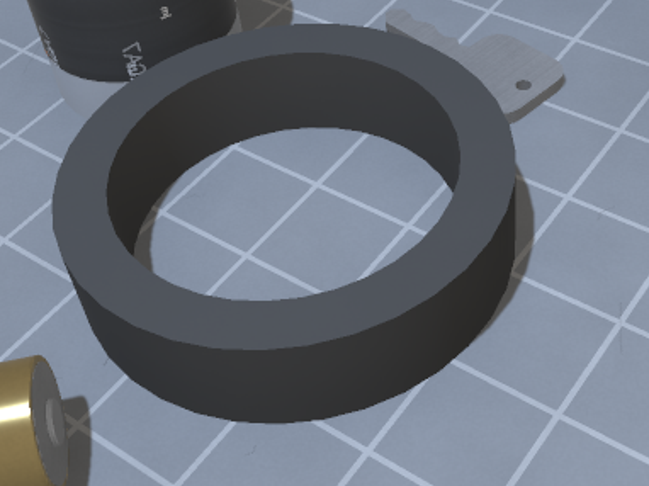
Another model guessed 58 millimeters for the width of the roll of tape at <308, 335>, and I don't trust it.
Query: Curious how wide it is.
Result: 93 millimeters
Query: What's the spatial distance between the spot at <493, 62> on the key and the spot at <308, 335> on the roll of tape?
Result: 112 millimeters
